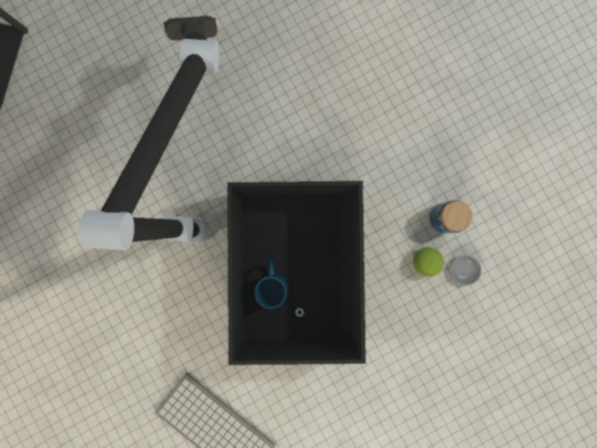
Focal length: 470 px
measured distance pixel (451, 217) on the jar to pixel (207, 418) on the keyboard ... 80.3 centimeters
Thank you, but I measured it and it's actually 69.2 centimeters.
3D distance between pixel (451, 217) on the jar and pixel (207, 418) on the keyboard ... 69.2 centimeters
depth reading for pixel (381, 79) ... 109.7 centimeters
